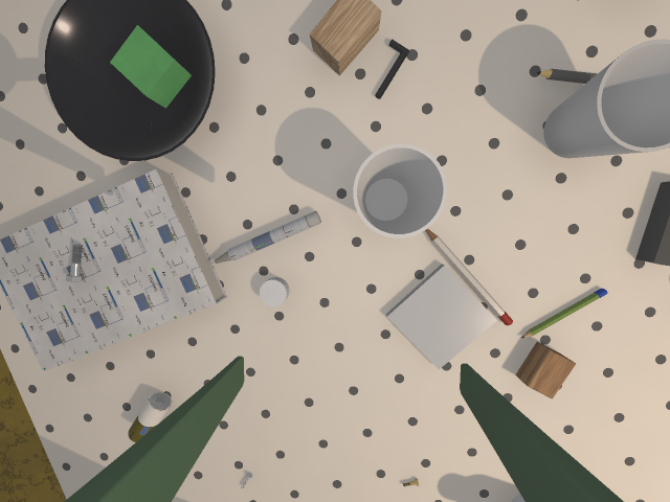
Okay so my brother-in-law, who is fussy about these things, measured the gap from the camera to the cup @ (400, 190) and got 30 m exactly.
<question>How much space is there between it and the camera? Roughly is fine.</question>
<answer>It looks closer to 30cm, so I'd double-check that 30 m.</answer>
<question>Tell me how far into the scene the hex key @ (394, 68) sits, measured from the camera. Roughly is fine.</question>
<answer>28cm.</answer>
